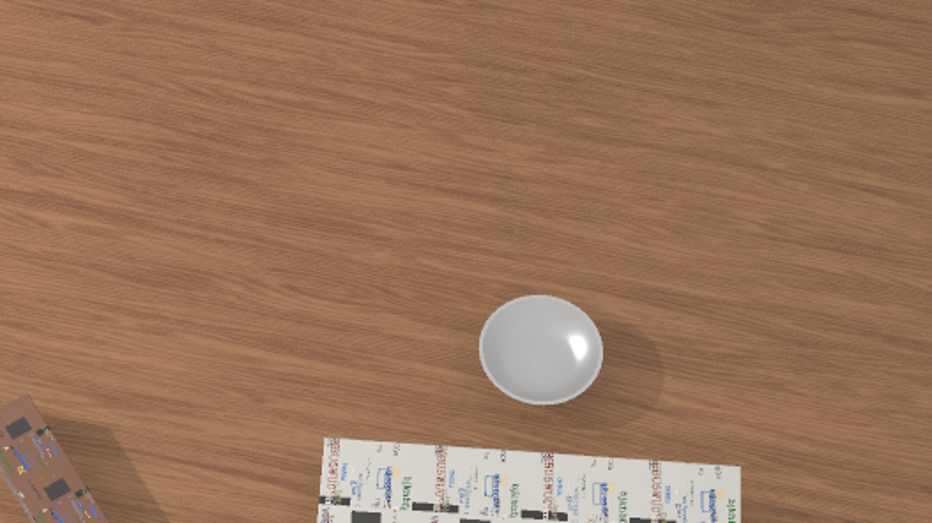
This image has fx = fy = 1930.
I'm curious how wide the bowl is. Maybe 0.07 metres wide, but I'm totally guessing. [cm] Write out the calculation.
Distance from the camera ≈ 147.1 cm
Endpoints: (480, 349), (602, 349)
Apparent size = 602 − 480 = 122 px
Real size = distance from the camera × apparent size ÷ focal length = 147.1 × 122 ÷ 1930 = 9.3 cm
